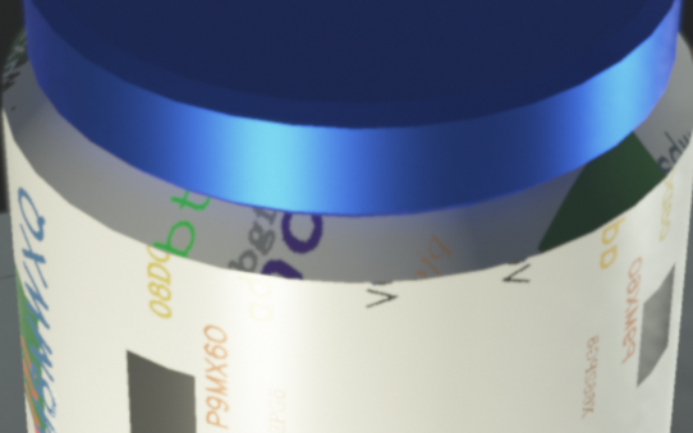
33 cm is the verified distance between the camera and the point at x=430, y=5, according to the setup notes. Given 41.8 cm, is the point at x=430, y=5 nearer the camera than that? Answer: Yes.
